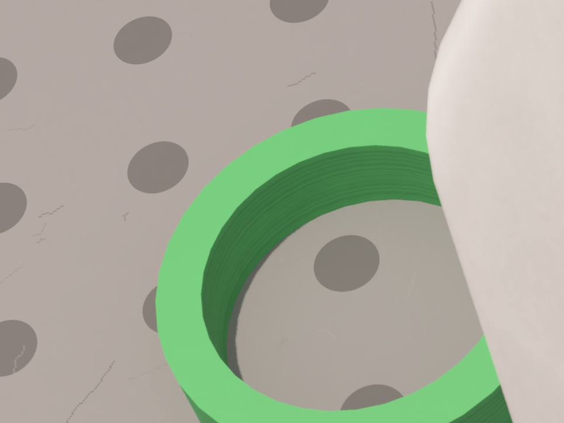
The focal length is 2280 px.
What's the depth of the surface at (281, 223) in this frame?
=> 0.59 m
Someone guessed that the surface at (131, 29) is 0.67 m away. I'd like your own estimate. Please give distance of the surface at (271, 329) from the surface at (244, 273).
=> 0.02 m
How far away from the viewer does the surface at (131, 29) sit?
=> 0.64 m
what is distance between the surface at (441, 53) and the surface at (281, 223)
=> 0.28 m
